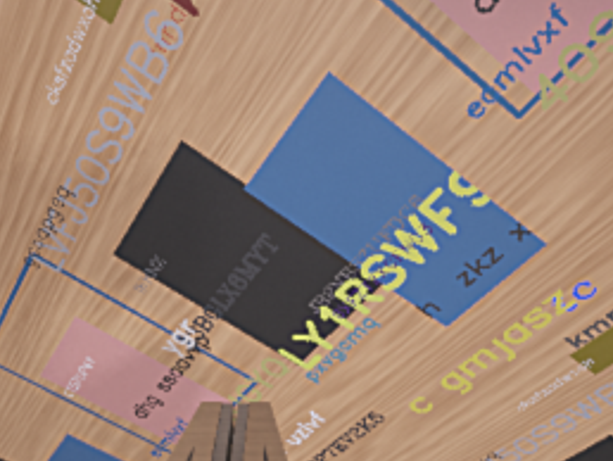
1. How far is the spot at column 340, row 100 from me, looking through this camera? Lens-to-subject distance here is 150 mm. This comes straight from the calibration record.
150 mm
